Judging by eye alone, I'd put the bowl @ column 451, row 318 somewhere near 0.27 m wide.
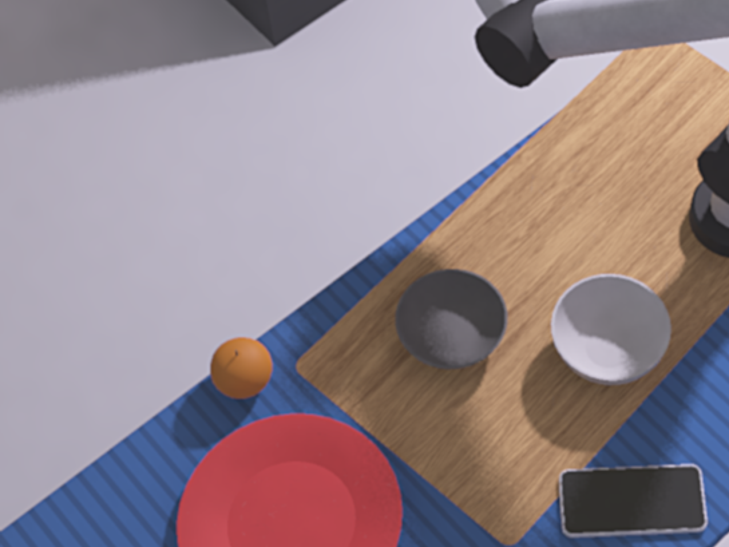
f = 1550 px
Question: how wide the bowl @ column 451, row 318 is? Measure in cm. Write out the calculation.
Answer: Depth ≈ 182.4 cm
Edge pixels: (413, 356), (488, 281)
Size in the image = √((488 - 413)² + (356 - 281)²) = 106 px
Physical size = depth · size in the image / focal length = 182.4 · 106 / 1550 = 12.5 cm
